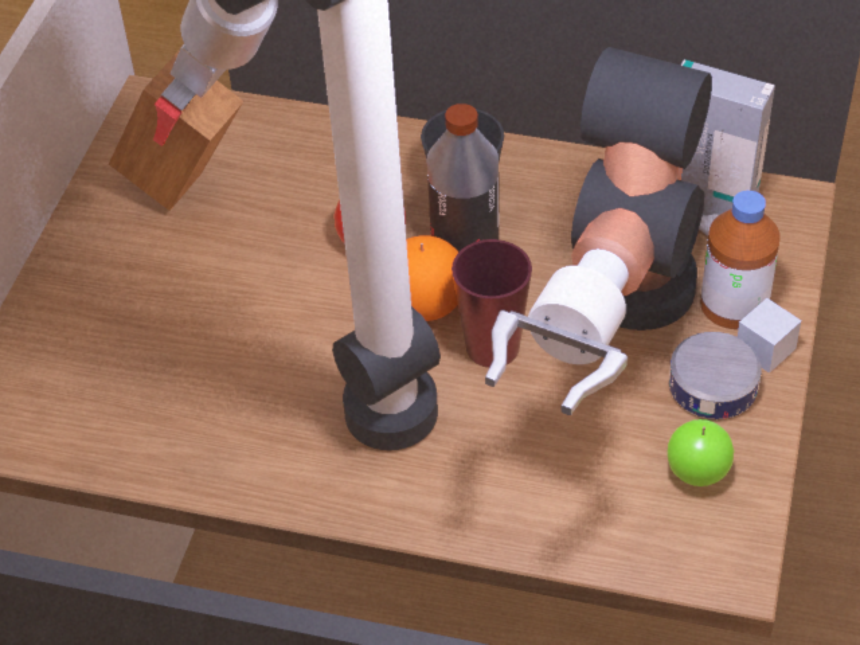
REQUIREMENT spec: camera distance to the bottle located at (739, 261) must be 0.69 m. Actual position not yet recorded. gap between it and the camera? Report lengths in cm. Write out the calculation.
Physical span ≈ 6.6 cm
Edge pixels: (705, 254), (774, 265)
Span in pixels = √((774 − 705)² + (265 − 254)²) = 70 px
Focal length ≈ 1720 px
Depth = focal length × physical span / span in pixels = 1720 × 6.6 / 70 = 162.2 cm
